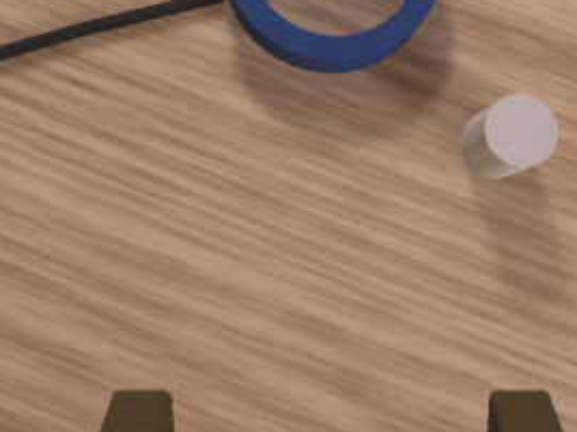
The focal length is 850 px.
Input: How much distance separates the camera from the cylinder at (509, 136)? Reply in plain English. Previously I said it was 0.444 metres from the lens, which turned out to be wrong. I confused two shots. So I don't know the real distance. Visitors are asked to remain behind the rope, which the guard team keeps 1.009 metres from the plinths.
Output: The cylinder at (509, 136) sits about 0.349 metres away.
